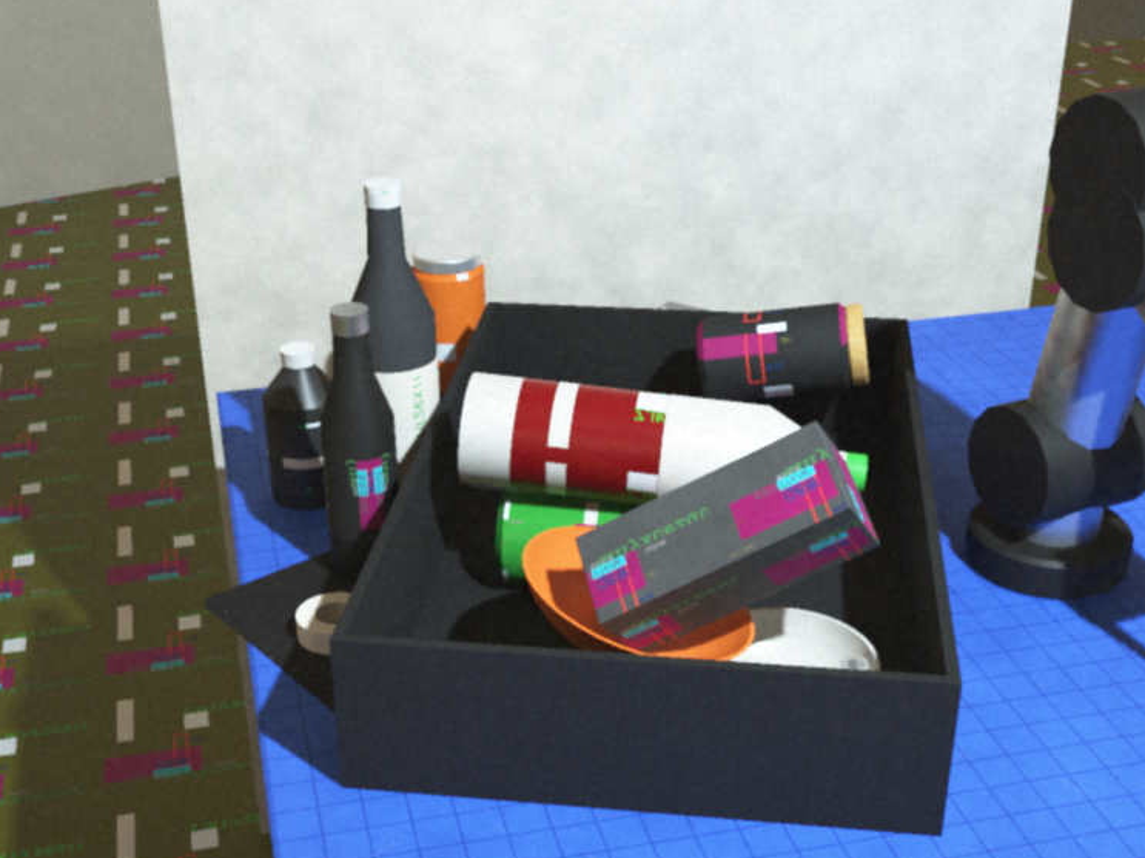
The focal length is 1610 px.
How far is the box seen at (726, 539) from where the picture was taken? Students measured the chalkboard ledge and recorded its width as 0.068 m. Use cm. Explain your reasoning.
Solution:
True size ≈ 9.2 cm
Edge pixels: (694, 481), (751, 603)
Apparent size = √((751 - 694)² + (603 - 481)²) = 135 px
Distance from the camera = focal length × true size / apparent size = 1610 × 9.2 / 135 = 109.7 cm
